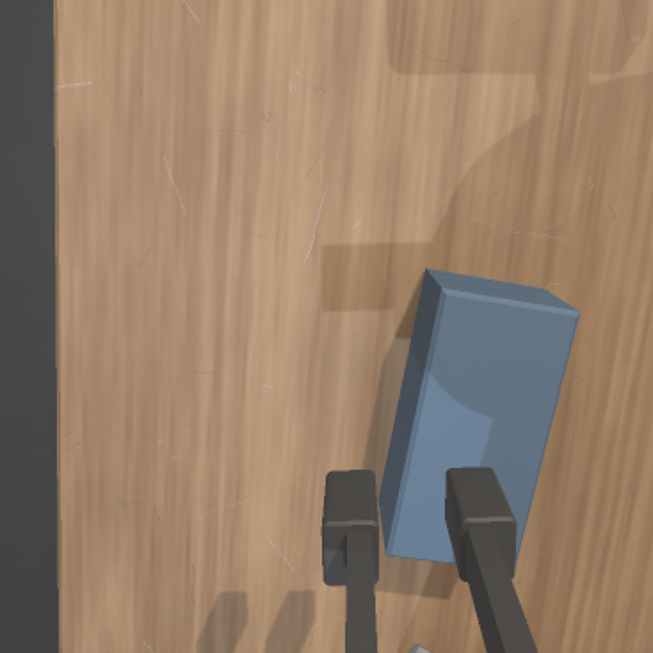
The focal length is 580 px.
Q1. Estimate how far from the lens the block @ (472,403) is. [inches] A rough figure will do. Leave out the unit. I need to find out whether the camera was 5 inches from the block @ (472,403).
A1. 7

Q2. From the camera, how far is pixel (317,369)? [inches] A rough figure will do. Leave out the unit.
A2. 8

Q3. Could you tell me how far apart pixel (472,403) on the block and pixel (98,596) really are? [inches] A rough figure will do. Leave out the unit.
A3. 6

